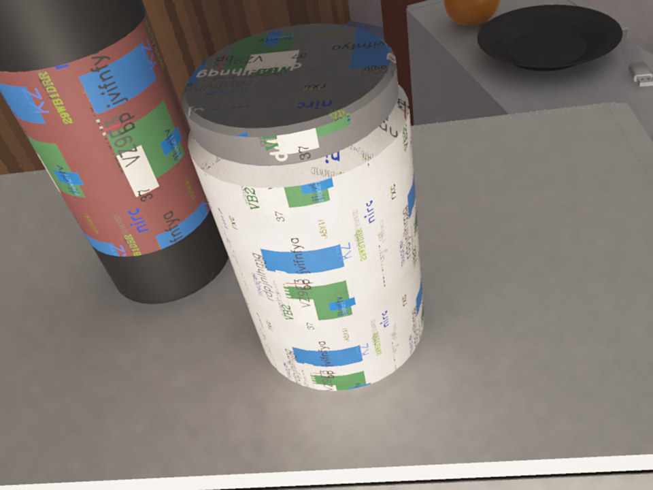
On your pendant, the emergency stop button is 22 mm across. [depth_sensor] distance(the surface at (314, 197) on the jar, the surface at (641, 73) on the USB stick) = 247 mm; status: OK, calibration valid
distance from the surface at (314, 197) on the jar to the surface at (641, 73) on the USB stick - 247 mm.
